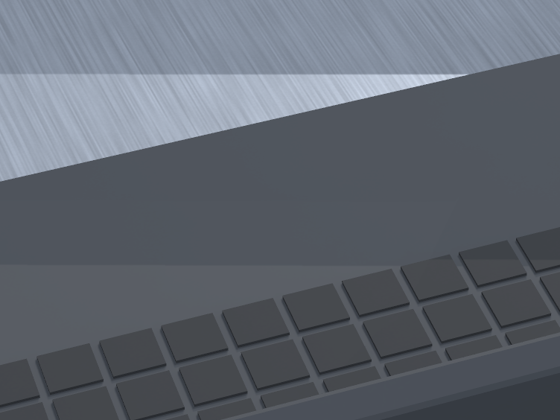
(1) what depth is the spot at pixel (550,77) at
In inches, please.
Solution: approximately 32.2 inches
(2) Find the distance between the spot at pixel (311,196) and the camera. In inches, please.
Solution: approximately 30.5 inches
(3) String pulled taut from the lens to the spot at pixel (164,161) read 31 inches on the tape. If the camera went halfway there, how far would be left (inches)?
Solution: 15.5 inches
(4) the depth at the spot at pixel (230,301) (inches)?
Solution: approximately 29 inches
